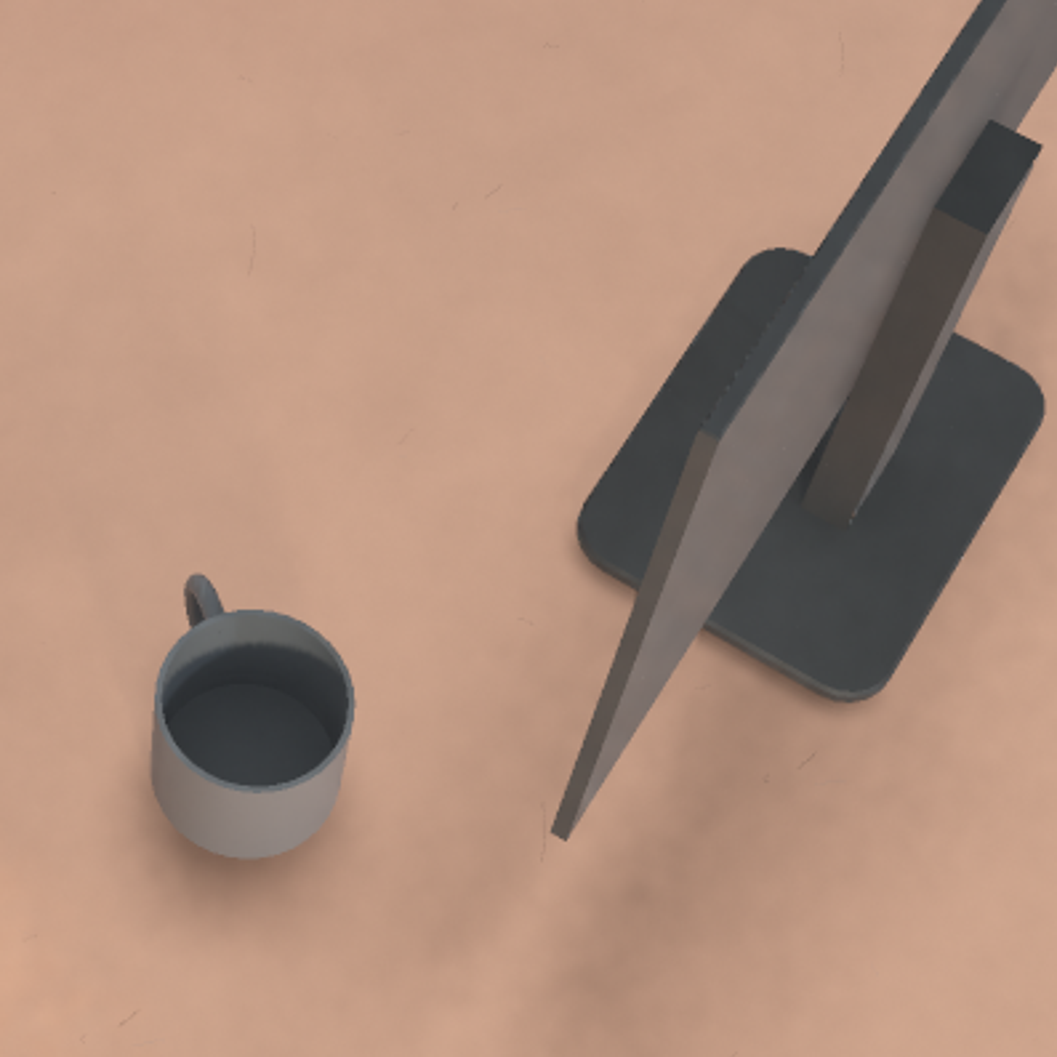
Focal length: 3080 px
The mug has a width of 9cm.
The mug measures 9cm across.
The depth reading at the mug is 139cm.
